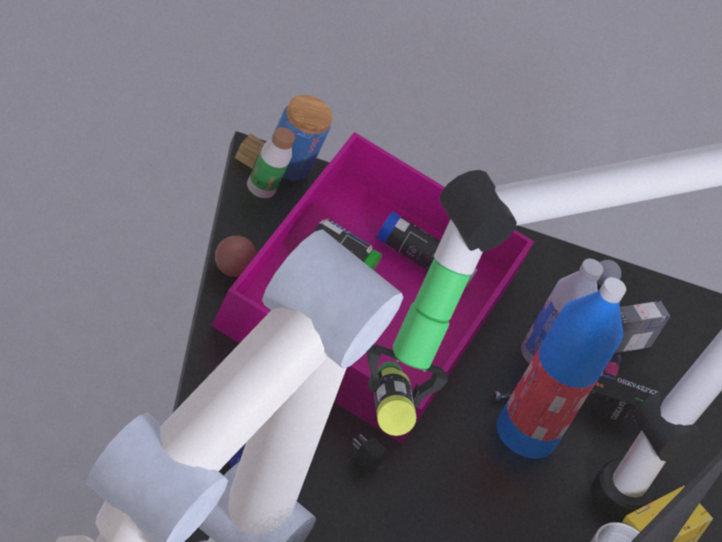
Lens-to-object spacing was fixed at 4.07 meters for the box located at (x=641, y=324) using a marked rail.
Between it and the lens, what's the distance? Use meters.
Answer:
4.07 meters
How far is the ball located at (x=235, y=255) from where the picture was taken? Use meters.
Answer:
3.91 meters
